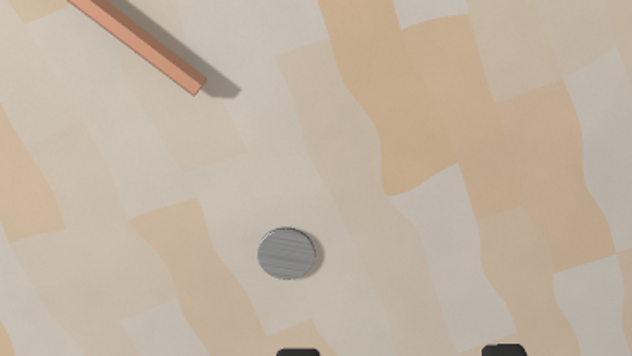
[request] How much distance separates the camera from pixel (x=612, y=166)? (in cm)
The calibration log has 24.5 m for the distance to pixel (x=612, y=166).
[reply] I think there's been a mix-up: it looks like 24.5 cm, not 24.5 m.
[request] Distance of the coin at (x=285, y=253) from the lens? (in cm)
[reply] 26 cm
